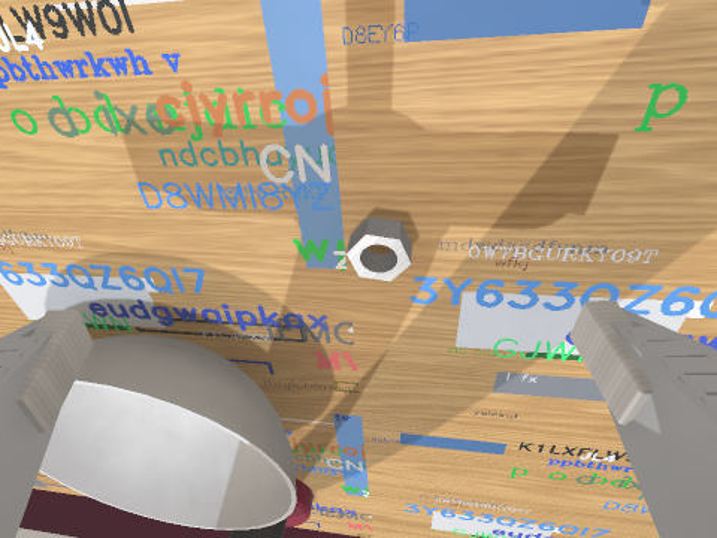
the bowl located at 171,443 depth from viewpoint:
13.9 inches
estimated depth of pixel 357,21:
6.1 inches
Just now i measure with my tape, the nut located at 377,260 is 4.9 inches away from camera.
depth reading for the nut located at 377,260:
4.9 inches
